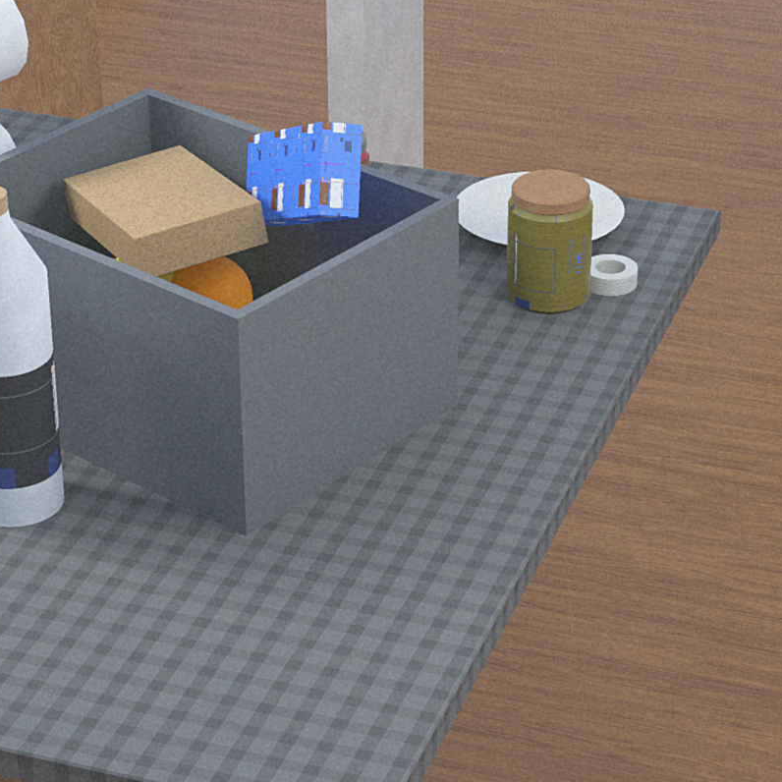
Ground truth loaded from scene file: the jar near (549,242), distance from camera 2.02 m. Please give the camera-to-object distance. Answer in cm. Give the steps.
Depth = 202.0 cm, as given
There's nothing to calculate: the depth is 202.0 cm.
